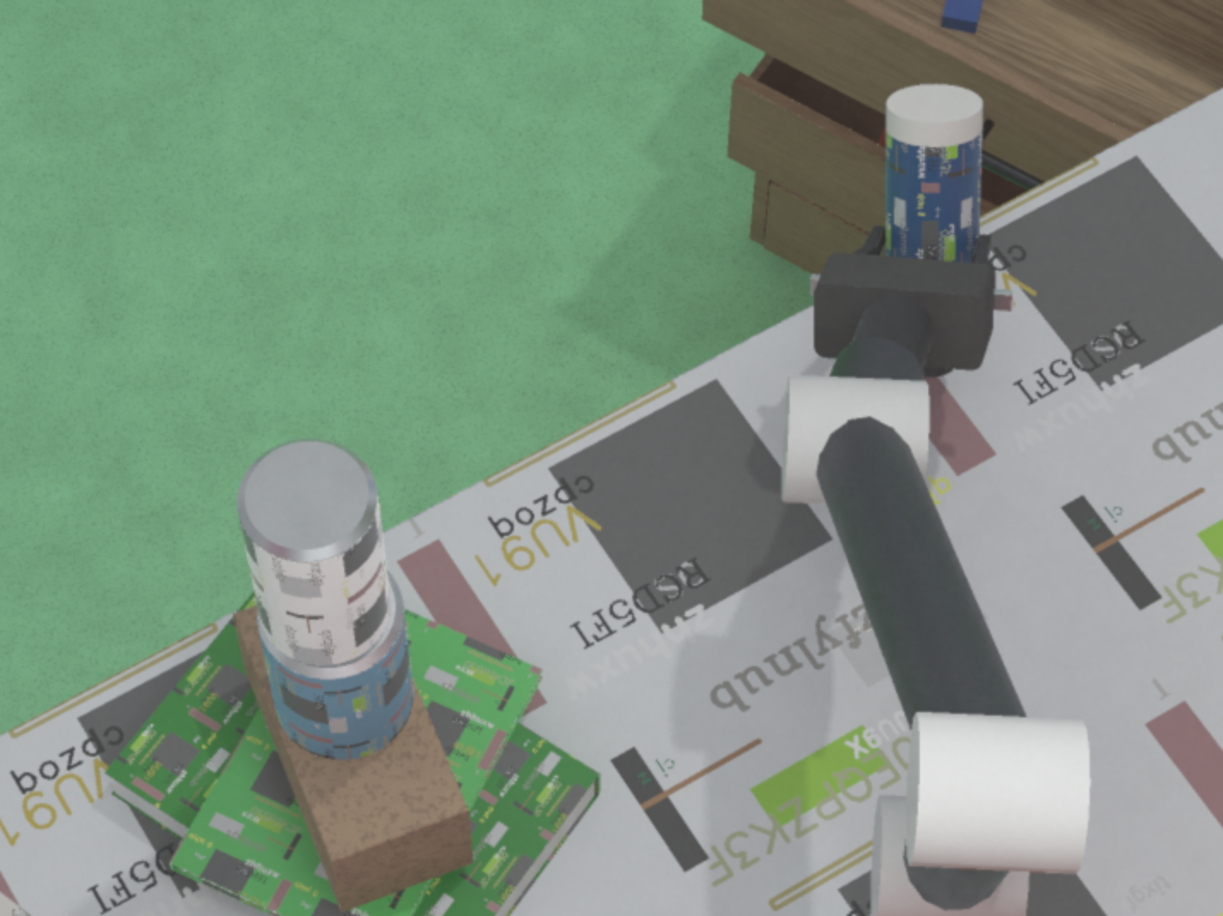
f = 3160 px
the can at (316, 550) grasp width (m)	0.06
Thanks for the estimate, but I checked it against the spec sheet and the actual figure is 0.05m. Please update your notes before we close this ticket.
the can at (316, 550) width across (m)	0.05
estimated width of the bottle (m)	0.04
